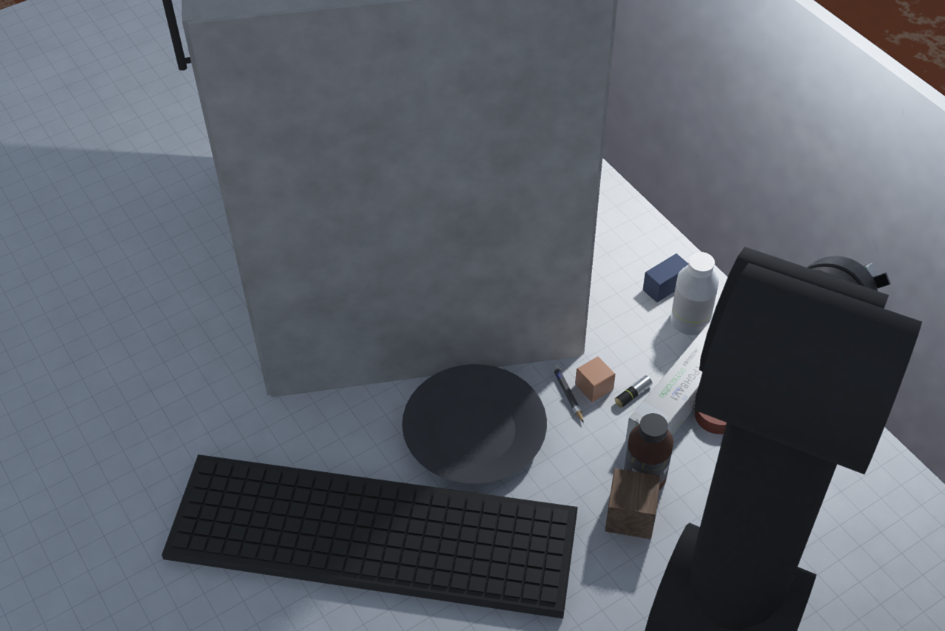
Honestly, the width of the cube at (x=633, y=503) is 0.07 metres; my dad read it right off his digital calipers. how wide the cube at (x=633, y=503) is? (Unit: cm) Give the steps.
Real size = 7.0 cm (as stated)
There's nothing to calculate: the width is 7.0 cm.
